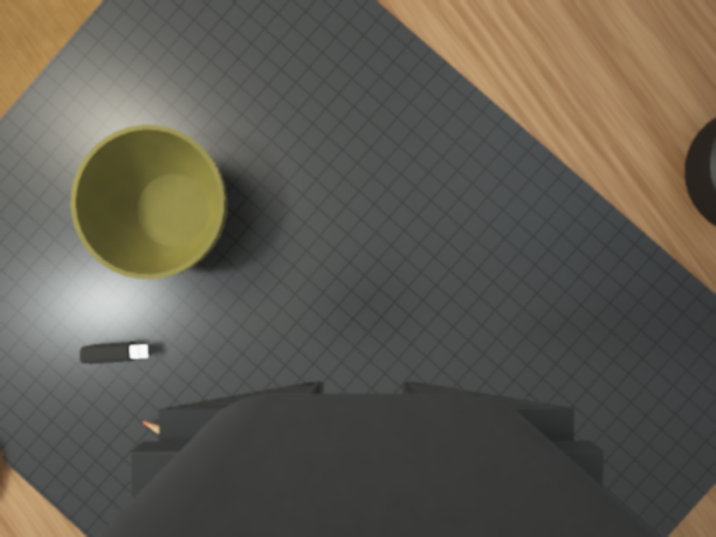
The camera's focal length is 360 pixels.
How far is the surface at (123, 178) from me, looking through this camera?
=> 0.242 meters
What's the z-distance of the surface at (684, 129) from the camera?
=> 0.25 meters
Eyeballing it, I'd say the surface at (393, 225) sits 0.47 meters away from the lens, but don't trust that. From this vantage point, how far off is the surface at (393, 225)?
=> 0.252 meters
